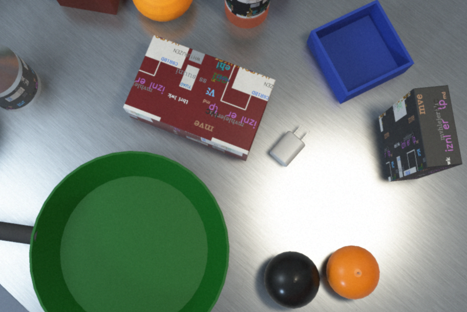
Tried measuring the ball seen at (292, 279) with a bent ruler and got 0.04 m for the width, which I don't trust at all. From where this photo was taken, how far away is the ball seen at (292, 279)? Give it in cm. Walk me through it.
True span ≈ 6.5 cm
Edge pixels: (263, 279), (319, 279)
Apparent span = 319 − 263 = 56 px
Focal length ≈ 630 px
Depth = focal length × true span / apparent span = 630 × 6.5 / 56 = 73.1 cm
